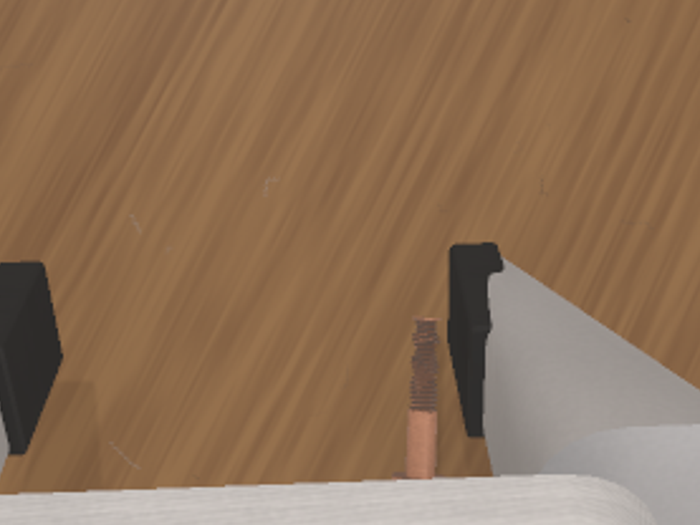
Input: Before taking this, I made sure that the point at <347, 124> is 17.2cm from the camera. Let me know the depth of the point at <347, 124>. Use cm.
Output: According to the information above, 17.2cm.
